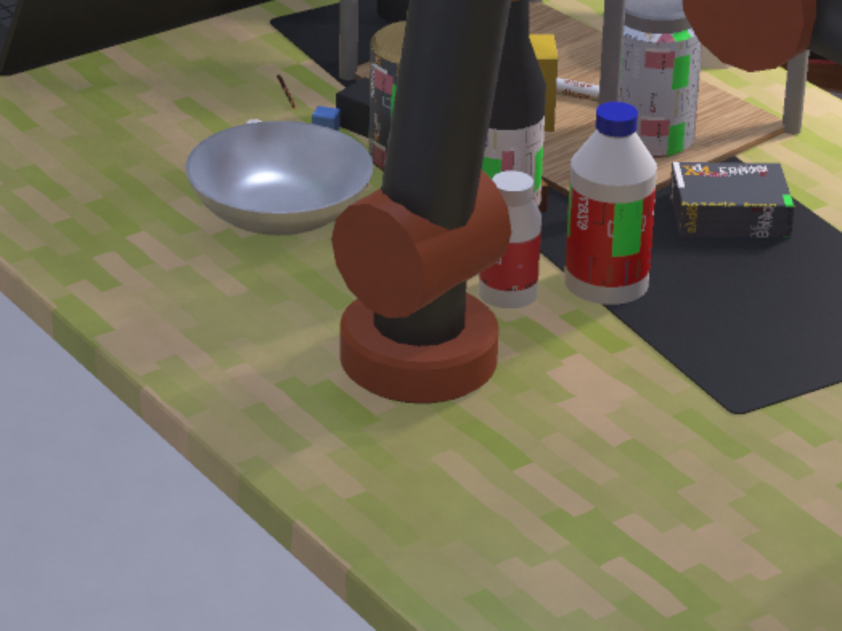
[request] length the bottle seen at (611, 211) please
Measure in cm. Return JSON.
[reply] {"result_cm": 15}
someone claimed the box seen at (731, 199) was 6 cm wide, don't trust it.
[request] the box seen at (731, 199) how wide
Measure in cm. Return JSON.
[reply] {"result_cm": 9}
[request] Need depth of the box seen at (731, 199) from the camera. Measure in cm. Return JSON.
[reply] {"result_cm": 206}
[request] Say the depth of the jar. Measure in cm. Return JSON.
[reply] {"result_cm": 212}
